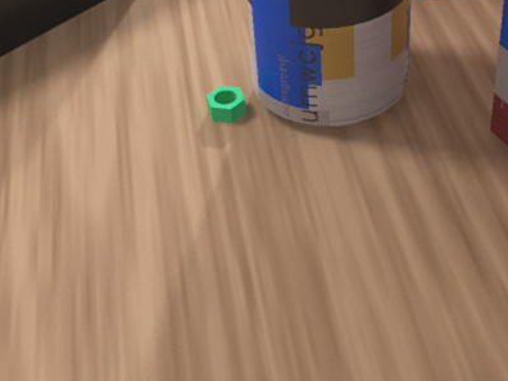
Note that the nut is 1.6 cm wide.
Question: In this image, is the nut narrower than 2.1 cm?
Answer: yes

